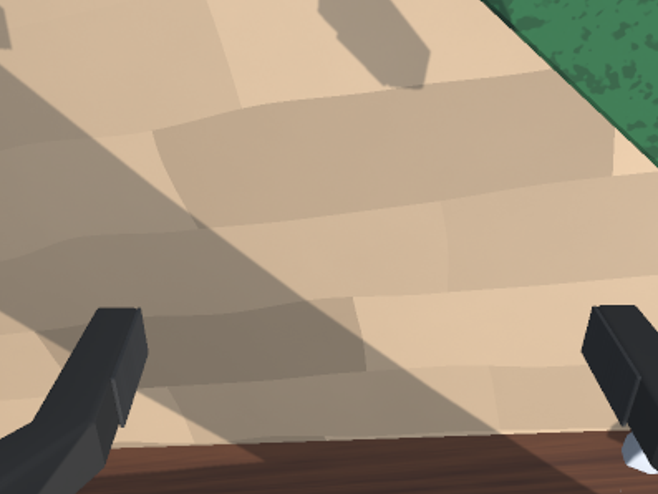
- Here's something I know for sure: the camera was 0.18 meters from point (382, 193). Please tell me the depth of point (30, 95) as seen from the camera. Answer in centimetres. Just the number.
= 17.1
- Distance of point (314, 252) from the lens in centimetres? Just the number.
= 19.7
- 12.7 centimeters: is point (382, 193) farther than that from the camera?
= yep
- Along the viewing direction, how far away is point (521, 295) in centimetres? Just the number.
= 19.9
